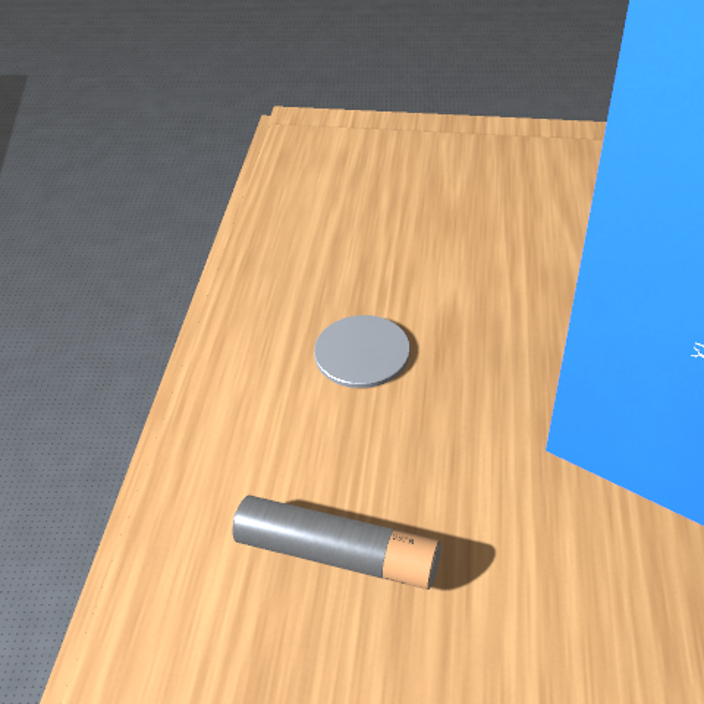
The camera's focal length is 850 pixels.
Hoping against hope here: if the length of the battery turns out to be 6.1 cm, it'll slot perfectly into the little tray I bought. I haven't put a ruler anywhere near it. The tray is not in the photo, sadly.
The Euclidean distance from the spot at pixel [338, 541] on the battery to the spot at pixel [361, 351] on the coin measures 6.3 cm.
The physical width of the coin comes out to 2.5 cm.
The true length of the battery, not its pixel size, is 4.5 cm.
